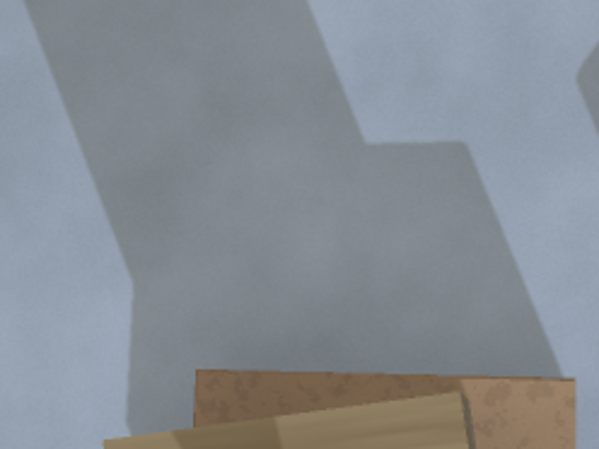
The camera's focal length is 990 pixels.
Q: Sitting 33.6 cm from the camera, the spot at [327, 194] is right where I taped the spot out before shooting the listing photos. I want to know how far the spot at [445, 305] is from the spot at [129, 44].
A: 14.7 cm
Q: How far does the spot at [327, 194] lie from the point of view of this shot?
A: 33.6 cm
